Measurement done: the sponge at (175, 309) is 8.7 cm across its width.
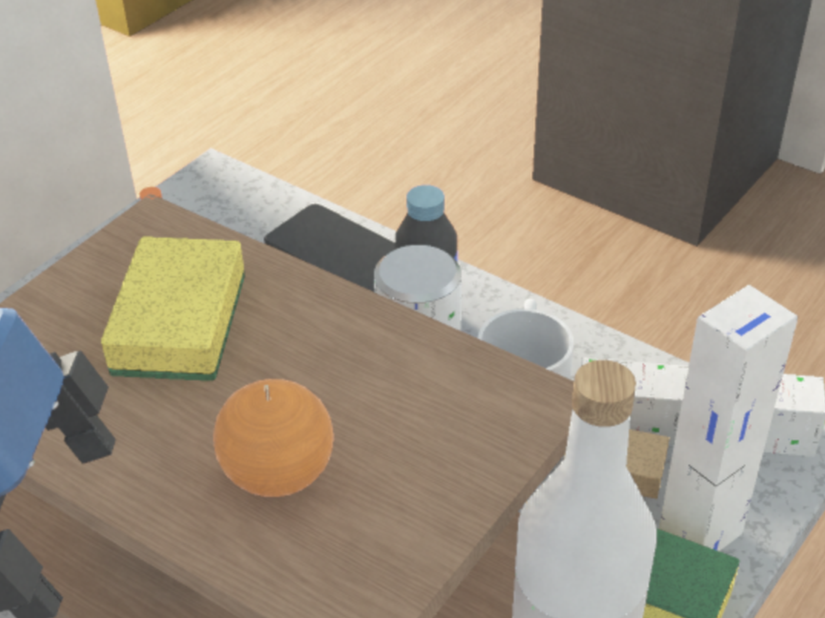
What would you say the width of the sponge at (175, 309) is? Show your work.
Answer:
Actual size = 8.7 cm (your figure)
No estimate is needed, so the answer is 8.7 cm.
